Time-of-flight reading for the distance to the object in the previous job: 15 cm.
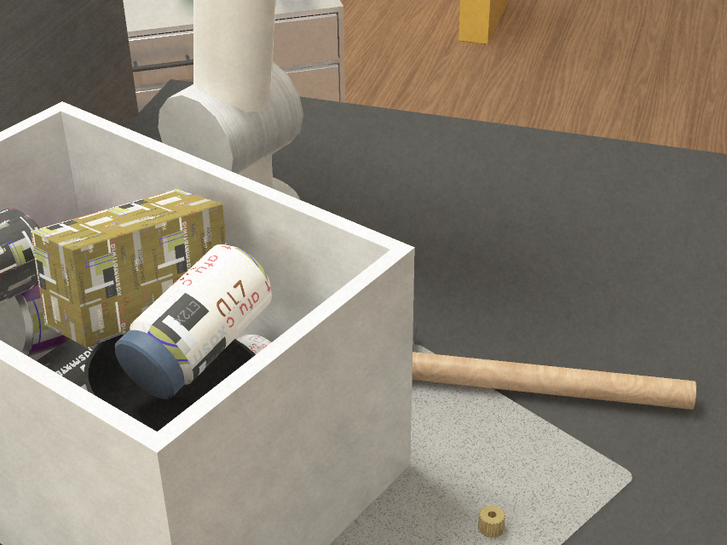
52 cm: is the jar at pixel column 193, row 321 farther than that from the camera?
yes

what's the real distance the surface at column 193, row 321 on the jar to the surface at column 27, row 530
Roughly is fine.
21 cm

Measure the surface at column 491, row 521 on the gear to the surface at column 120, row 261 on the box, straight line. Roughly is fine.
34 cm

